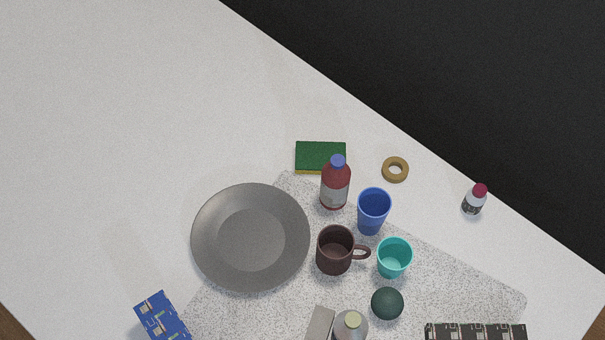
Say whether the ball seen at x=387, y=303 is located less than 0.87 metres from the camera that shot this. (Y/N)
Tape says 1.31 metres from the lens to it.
N
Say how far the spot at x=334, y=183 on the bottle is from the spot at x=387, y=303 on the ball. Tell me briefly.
I get 0.26 metres.
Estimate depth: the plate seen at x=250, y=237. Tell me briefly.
The camera is 1.44 metres from the plate seen at x=250, y=237.
